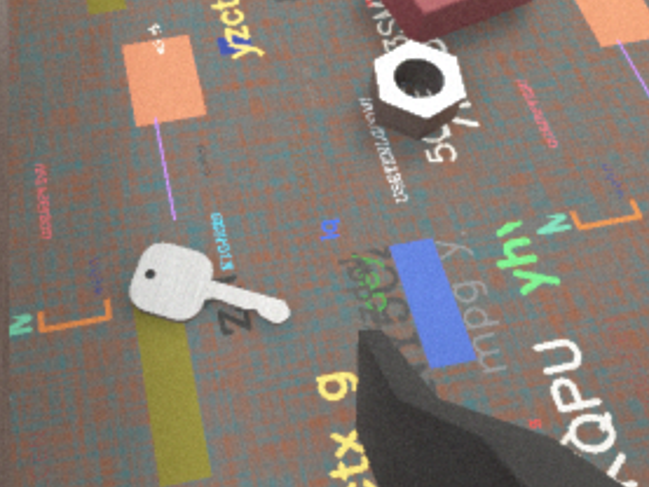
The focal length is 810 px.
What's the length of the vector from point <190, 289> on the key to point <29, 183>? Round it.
8 centimeters

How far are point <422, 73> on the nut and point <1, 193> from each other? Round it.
17 centimeters

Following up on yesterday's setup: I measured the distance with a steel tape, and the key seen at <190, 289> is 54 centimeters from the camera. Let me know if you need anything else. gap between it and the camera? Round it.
54 centimeters

